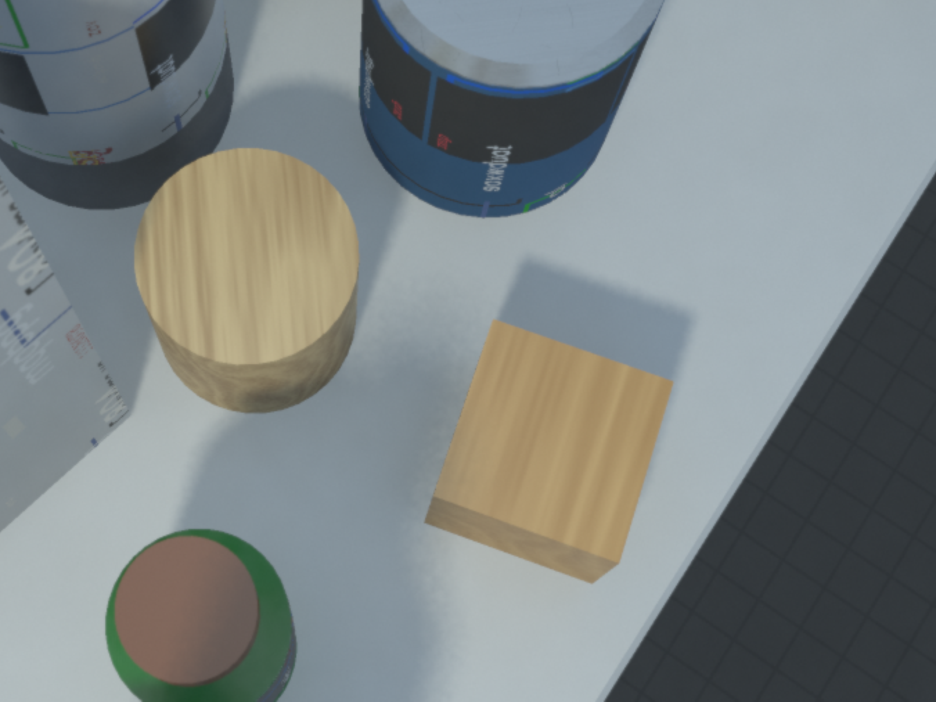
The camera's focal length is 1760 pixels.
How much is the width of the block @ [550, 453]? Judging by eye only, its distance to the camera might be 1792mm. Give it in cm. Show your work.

Distance from the camera ≈ 43.9 cm
Endpoints: (458, 422), (642, 485)
Apparent size = √((642 - 458)² + (485 - 422)²) = 194 px
Physical size = distance from the camera · apparent size / focal length = 43.9 · 194 / 1760 = 4.8 cm
